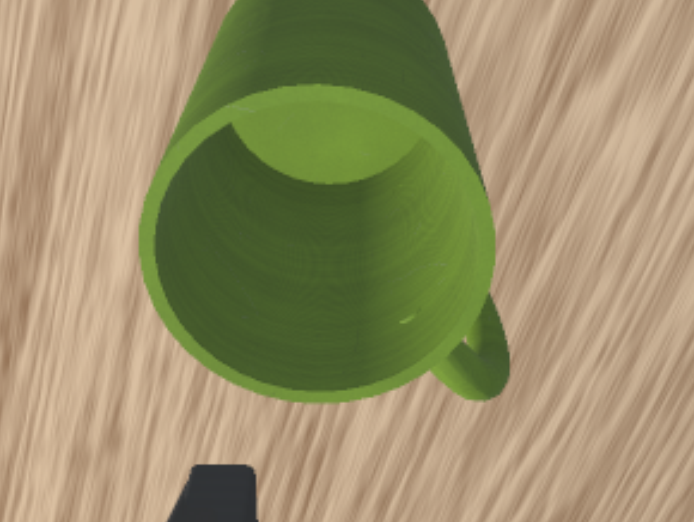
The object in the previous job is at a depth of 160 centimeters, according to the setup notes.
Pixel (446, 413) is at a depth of 34 centimeters.
